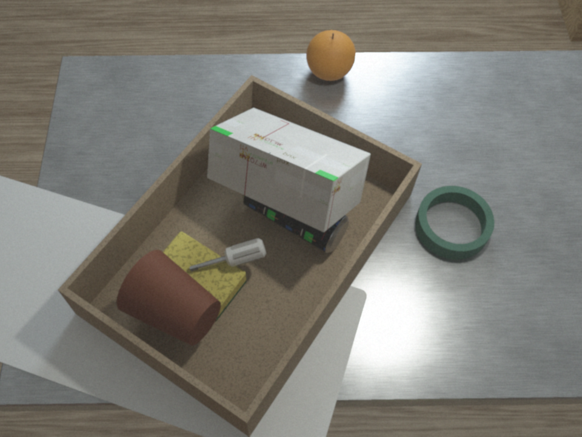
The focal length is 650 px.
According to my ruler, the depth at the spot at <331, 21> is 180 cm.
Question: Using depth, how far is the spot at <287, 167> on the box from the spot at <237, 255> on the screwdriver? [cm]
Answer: 10.1

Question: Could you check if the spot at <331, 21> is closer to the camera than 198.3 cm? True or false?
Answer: true

